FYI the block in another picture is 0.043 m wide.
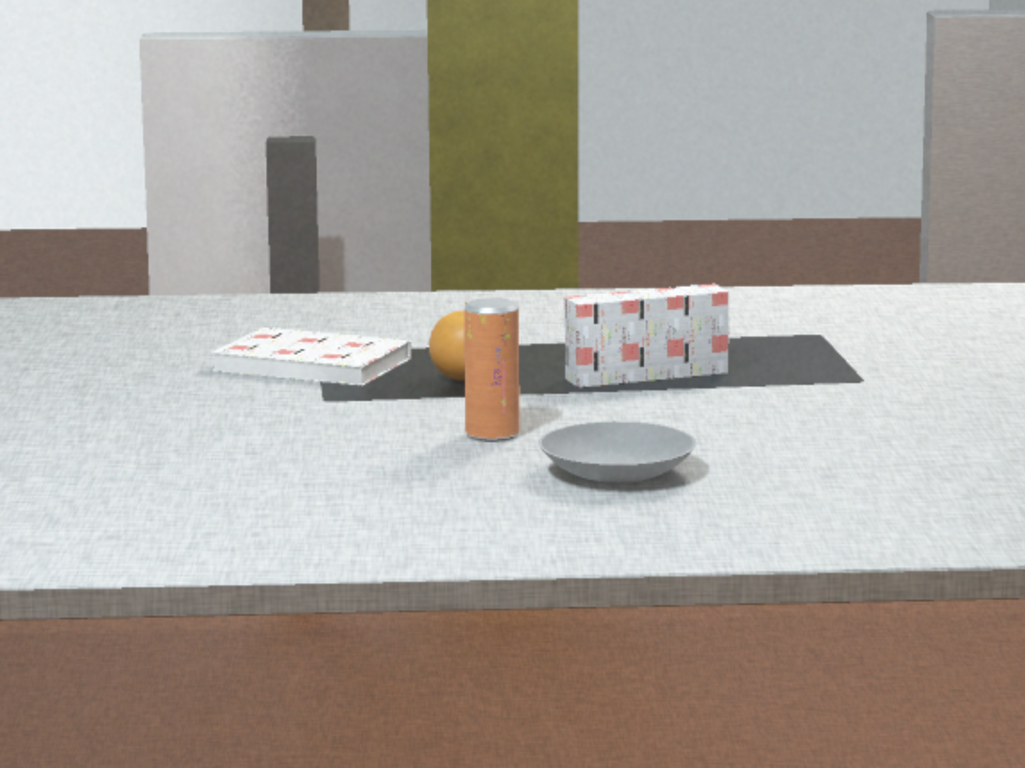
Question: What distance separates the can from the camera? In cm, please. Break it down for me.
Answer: True size ~ 5.0 cm
Endpoints: (465, 369), (517, 369)
Apparent size = 517 - 465 = 52 px
Focal length ~ 2690 px
Distance from the camera = focal length * true size / apparent size = 2690 * 5.0 / 52 = 258.7 cm
